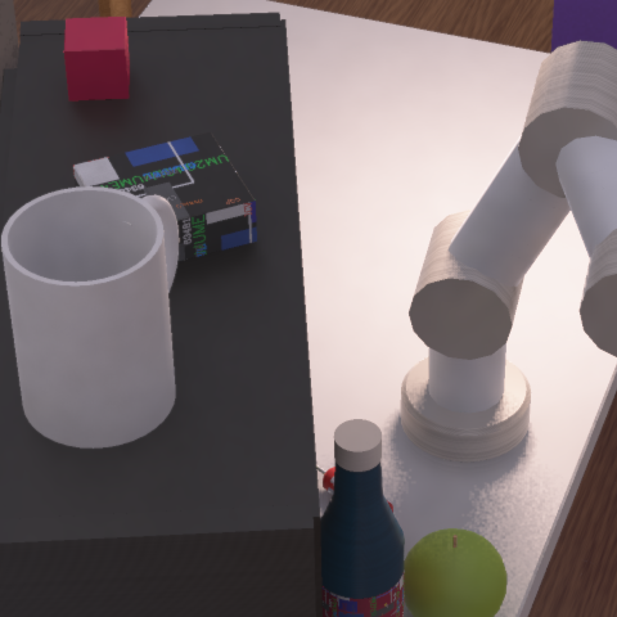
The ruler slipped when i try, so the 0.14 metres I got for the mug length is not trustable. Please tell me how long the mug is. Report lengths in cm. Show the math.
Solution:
Distance ≈ 111.6 cm
Opposite edges: (89, 187), (89, 447)
Size in the image = 447 - 187 = 260 px
Focal length ≈ 2250 px
Real size = distance × size in the image / focal length = 111.6 × 260 / 2250 = 12.9 cm
